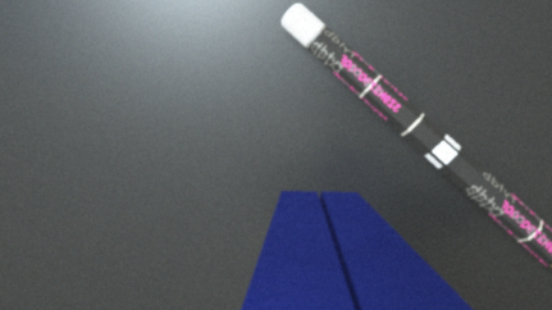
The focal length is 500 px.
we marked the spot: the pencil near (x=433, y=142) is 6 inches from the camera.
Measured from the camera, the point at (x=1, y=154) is 7 inches away.
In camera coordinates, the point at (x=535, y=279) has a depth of 6 inches.
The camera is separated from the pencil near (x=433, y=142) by 6 inches.
